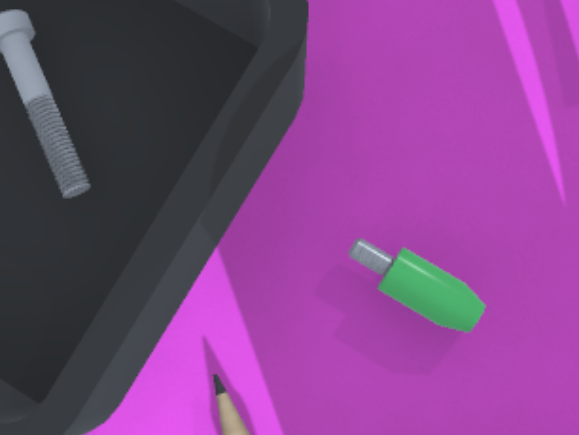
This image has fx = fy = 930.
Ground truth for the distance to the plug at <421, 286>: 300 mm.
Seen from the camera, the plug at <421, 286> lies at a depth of 300 mm.
